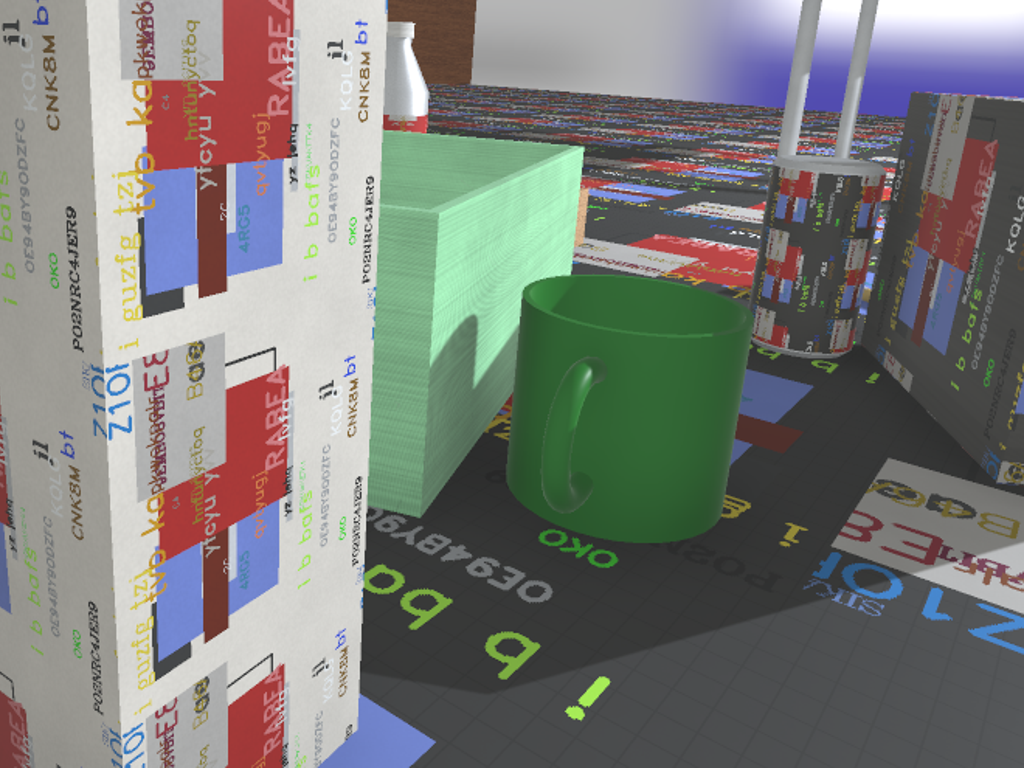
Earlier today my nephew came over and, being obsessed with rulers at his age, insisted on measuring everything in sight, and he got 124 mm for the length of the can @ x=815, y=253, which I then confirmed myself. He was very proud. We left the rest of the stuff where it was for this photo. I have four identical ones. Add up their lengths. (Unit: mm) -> That would be 496 mm.
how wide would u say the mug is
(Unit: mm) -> For the mug, the width is 85 mm.
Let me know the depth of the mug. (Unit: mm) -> Along the camera's viewing axis, the mug is 315 mm out.
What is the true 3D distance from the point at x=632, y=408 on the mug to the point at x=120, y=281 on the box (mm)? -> Straight-line distance, the point at x=632, y=408 on the mug to the point at x=120, y=281 on the box: 221 mm.
